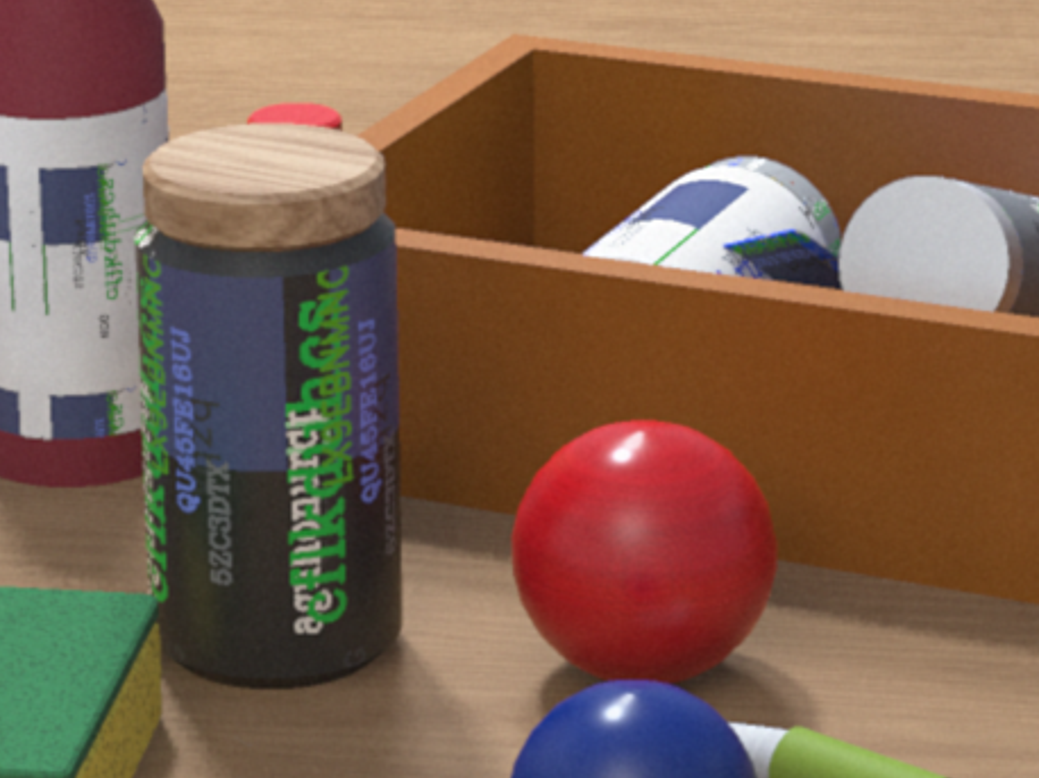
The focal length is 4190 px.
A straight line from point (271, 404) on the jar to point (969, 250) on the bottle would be 219 mm long.
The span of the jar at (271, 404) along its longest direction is 142 mm.
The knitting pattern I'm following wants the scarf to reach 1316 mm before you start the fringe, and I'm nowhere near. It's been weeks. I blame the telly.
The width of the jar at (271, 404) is 64 mm.
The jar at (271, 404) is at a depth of 1031 mm.
